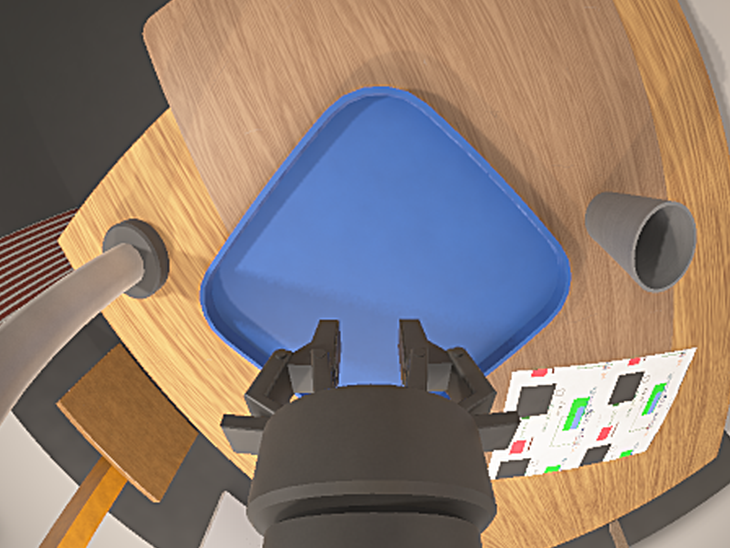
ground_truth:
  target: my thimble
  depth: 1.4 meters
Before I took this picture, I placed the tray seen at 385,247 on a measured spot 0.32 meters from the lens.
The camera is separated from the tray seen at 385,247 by 0.32 meters.
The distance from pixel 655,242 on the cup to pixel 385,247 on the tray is 0.25 meters.
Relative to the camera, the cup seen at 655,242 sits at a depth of 0.24 meters.
